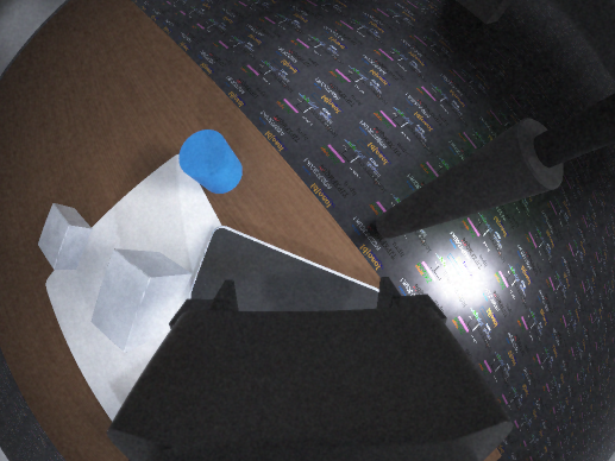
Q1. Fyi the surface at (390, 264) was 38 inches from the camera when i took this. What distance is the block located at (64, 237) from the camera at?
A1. 8 inches

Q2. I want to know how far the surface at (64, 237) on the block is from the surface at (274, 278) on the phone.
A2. 9.9 inches

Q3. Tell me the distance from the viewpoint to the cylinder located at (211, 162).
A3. 7.7 inches

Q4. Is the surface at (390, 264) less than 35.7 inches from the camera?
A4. no

